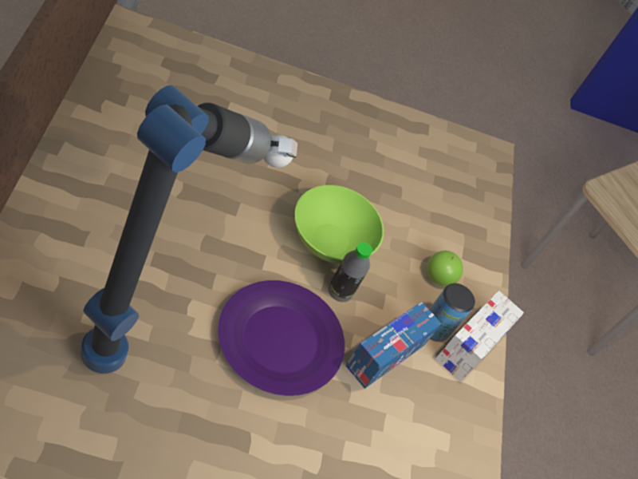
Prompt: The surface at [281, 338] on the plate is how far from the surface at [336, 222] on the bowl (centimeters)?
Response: 32 cm

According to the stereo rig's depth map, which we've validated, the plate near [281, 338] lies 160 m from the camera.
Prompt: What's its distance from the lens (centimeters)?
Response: I think there's been a mix-up: it looks like 160 cm, not 160 m.

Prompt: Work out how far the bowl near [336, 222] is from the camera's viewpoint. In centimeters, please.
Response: 180 cm

